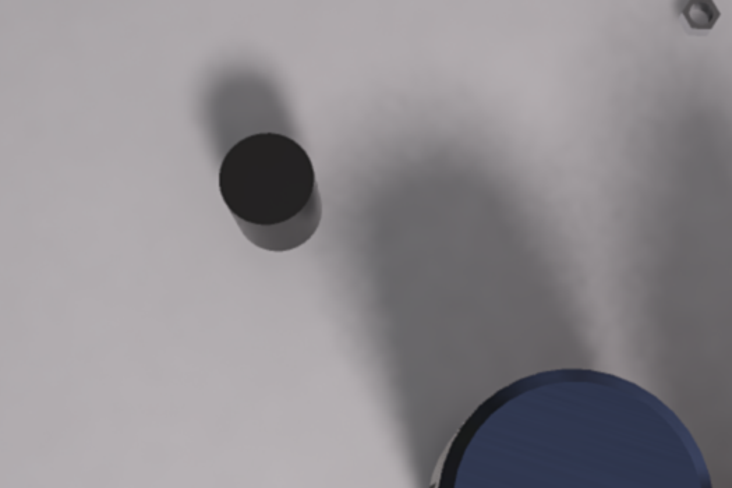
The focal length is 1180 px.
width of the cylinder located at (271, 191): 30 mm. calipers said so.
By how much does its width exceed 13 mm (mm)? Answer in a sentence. That comes to 17 mm.
